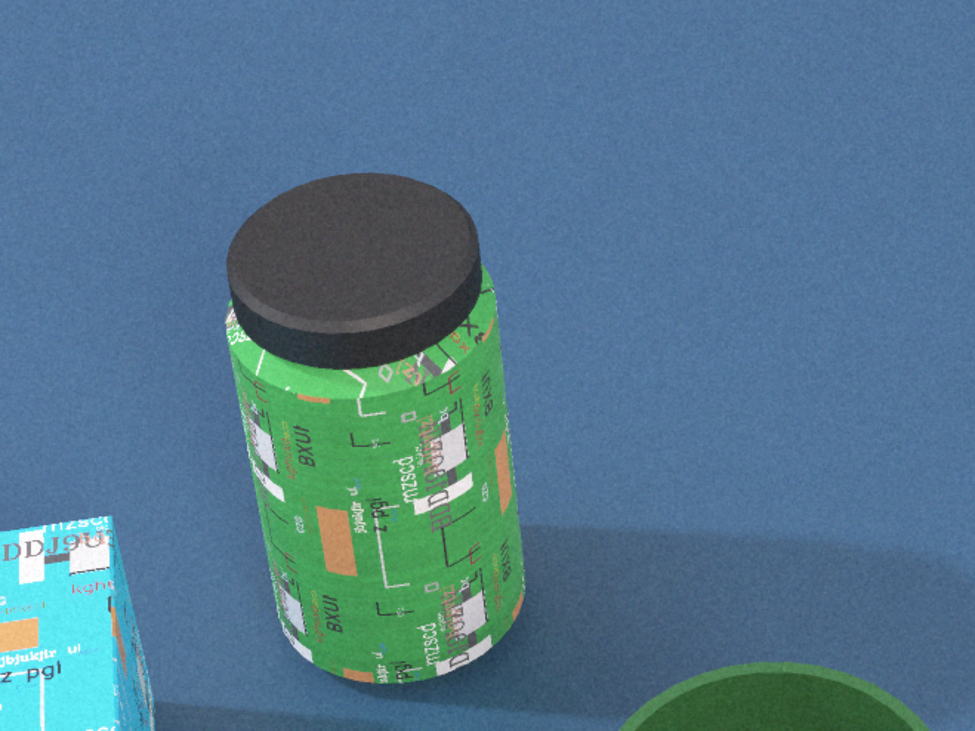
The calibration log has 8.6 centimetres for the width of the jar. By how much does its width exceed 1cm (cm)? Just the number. 7.6
